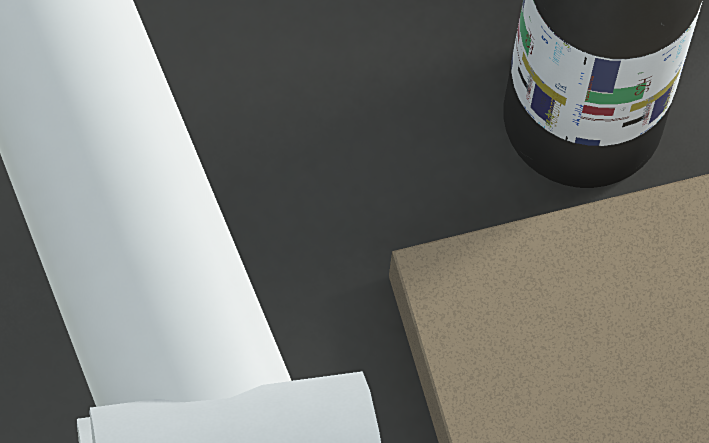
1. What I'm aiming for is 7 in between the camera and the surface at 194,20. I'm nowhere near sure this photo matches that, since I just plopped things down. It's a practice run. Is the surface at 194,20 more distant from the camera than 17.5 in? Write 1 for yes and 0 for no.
1
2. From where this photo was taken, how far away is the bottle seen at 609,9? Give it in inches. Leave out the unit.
48.9
